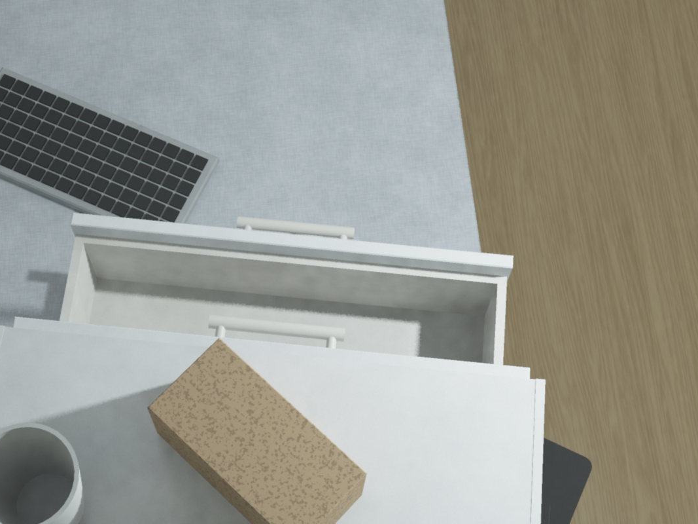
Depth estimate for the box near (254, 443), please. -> About 85.2 cm
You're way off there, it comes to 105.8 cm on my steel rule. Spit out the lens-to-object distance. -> 105.8 cm
